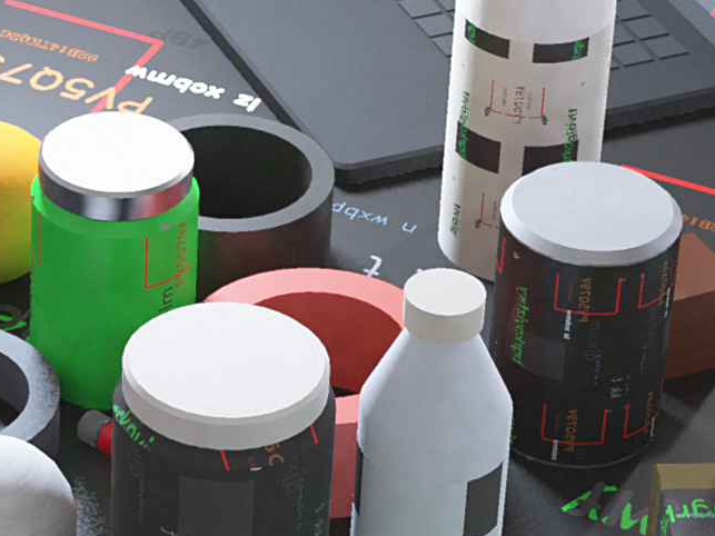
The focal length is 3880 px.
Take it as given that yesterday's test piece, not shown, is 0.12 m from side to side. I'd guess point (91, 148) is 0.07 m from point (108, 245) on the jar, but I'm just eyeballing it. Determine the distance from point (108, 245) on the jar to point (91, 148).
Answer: About 0.04 m, straight-line.
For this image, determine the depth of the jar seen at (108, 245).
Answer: Maybe 1.58 m.
